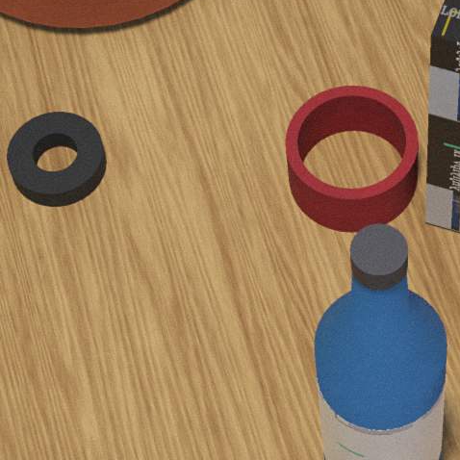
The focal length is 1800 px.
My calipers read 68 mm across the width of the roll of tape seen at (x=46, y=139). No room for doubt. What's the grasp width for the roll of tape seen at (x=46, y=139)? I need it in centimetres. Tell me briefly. From what you told me, 6.8 cm.
